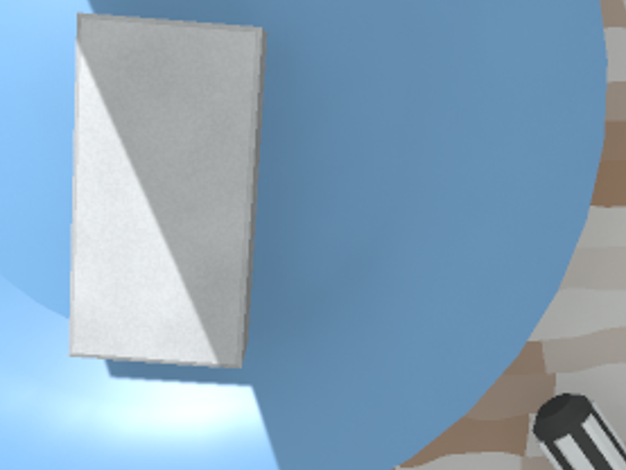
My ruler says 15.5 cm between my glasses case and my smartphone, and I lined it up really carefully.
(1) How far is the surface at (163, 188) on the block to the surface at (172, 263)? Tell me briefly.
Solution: About 1.6 cm.
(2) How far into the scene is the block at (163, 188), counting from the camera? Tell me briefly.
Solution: Close to 22.3 cm.
